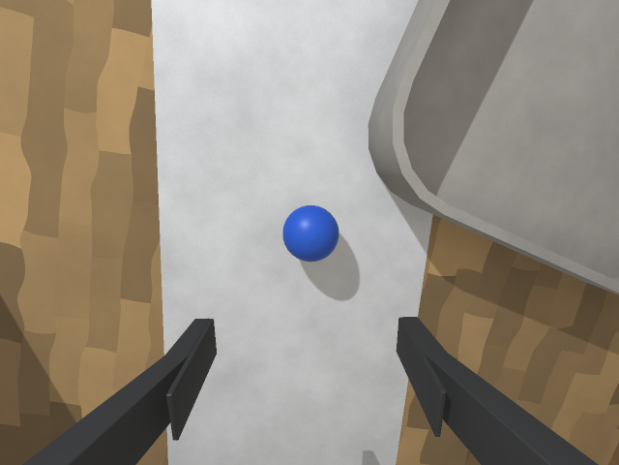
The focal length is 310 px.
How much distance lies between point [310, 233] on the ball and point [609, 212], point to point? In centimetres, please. My estimate is 26.5 centimetres.
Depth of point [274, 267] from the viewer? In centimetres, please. Its depth is about 25.8 centimetres.
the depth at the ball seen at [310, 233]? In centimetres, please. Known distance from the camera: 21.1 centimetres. 21.1 centimetres.
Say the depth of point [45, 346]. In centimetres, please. Depth: 26.1 centimetres.
